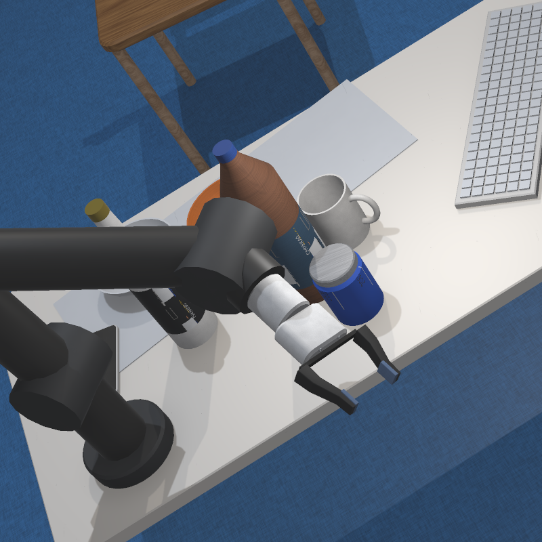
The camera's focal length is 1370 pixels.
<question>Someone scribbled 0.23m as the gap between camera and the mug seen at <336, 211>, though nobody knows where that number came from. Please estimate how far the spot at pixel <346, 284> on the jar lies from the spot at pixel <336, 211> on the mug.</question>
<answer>It comes to 0.16m.</answer>
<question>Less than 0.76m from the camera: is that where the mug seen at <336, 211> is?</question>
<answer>no</answer>
